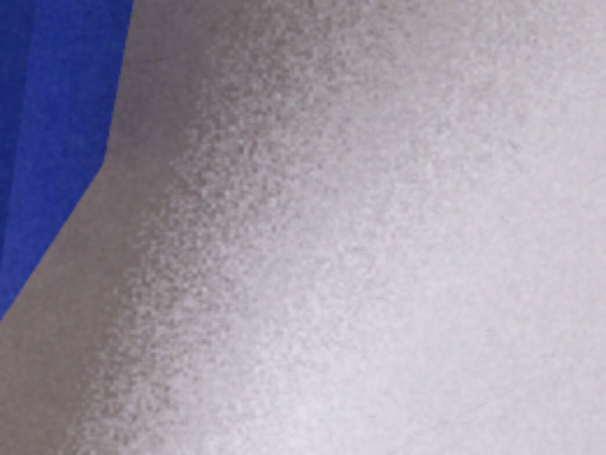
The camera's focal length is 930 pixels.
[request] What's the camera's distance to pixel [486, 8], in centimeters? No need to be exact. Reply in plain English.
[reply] The camera is 14 centimetres from pixel [486, 8].
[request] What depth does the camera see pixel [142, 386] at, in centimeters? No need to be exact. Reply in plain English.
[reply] About 18 centimetres from the camera.
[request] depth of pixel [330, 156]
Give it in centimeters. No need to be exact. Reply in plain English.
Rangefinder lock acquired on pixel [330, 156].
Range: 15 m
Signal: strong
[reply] That 15 m doesn't fit this picture. I'd estimate 15 centimetres.
